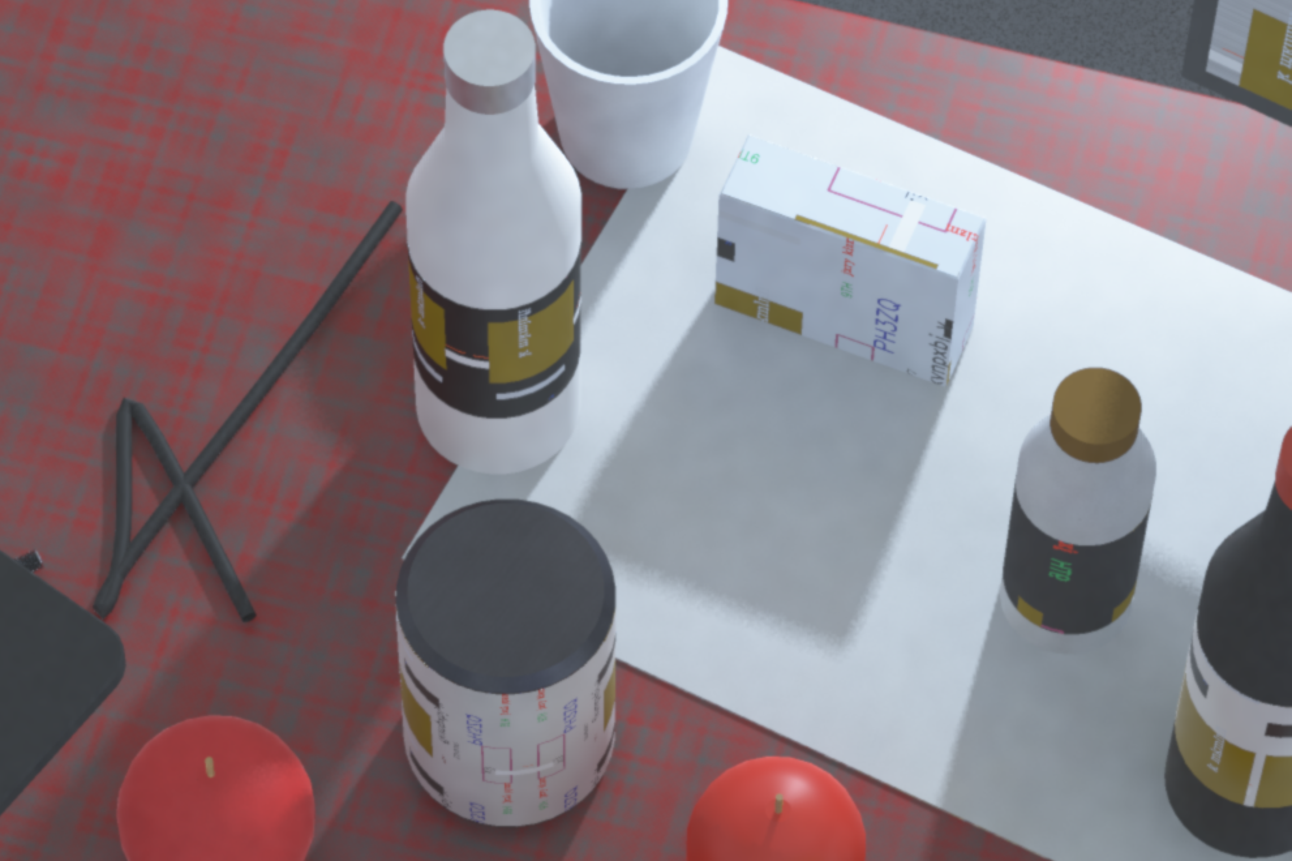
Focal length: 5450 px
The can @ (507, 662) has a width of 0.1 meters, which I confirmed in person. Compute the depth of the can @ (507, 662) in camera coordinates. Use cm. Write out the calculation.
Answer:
Real span = 10.0 cm, as given
Edges: (399, 662), (614, 662)
Apparent span = 614 - 399 = 215 px
Depth = focal length * real span / apparent span = 5450 * 10.0 / 215 = 253.5 cm
